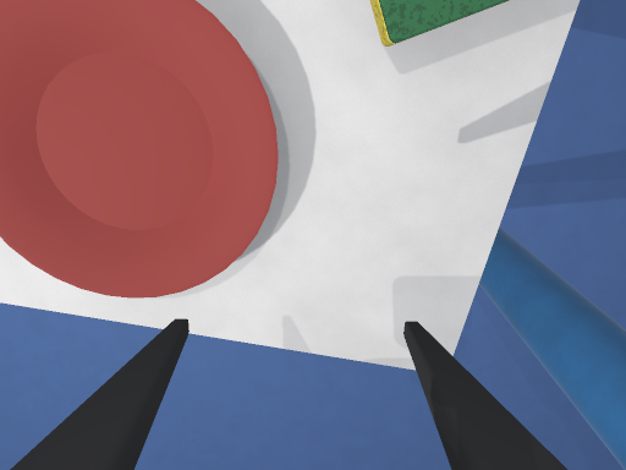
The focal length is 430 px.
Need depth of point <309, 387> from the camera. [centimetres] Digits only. 126.6
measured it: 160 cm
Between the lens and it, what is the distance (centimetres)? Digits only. 160
